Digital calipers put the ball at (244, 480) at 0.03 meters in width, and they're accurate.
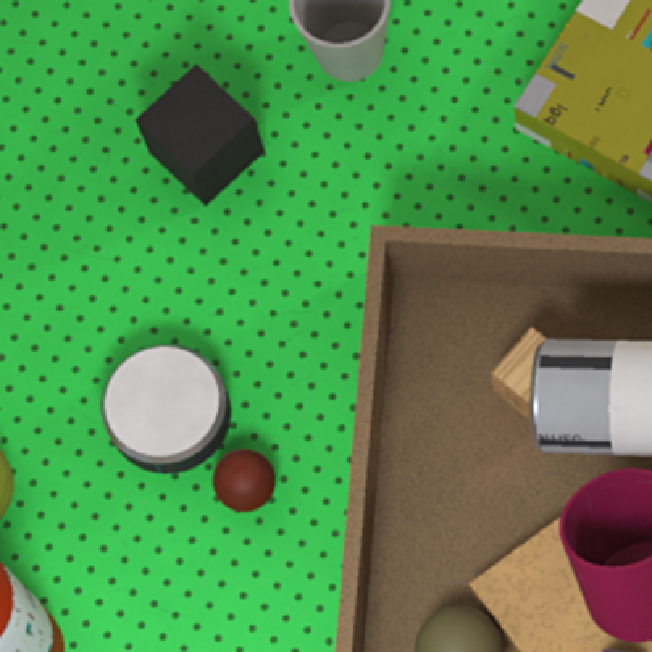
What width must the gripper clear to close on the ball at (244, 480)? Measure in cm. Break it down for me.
Physical span ≈ 3.0 cm (your figure)
No estimate is needed, so the answer is 3.0 cm.
